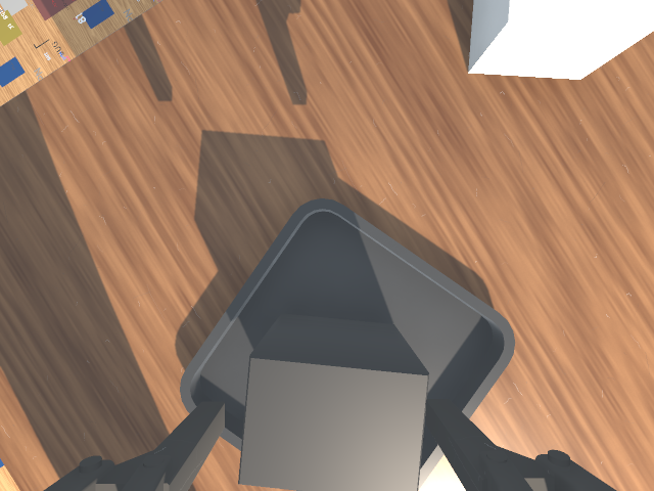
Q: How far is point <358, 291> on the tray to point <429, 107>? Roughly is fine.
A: Around 5 inches.
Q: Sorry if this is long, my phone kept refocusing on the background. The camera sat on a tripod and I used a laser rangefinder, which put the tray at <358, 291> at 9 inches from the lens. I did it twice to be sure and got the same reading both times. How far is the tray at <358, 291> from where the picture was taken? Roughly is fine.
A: 9 inches.
